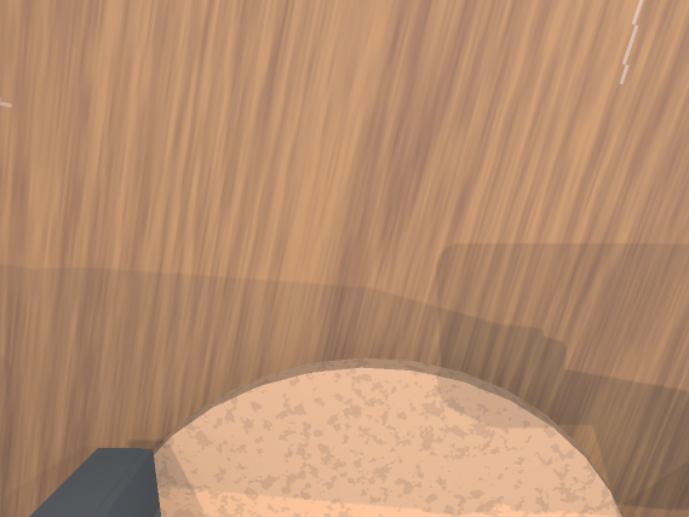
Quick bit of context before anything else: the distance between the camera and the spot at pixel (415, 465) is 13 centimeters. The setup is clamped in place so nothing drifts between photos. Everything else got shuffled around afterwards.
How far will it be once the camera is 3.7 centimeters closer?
It works out to 9.3 centimeters.
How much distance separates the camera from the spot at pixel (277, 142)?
The camera is 11.9 centimeters from the spot at pixel (277, 142).
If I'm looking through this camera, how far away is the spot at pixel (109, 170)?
12.2 centimeters.
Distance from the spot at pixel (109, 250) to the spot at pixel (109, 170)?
It comes to 1.5 centimeters.
